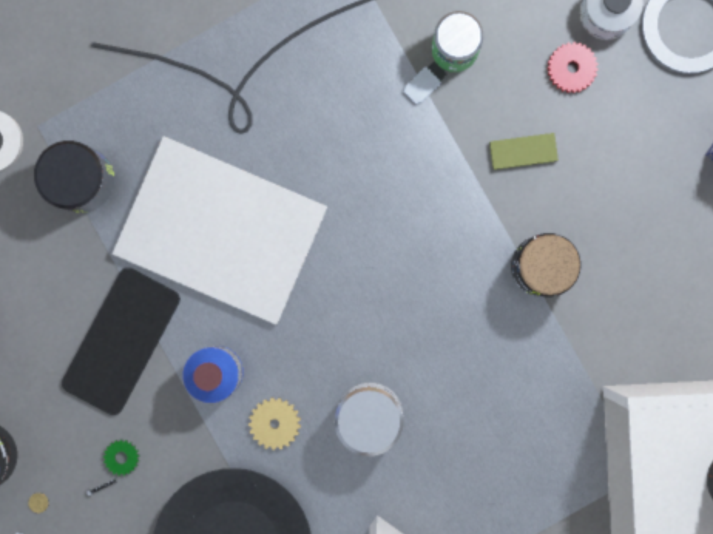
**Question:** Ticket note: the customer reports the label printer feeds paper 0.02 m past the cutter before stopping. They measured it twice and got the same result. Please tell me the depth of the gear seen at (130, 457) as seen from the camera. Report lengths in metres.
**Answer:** 2.45 m.

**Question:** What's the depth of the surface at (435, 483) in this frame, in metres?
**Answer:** 2.46 m.

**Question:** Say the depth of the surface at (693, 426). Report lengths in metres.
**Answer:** 2.19 m.

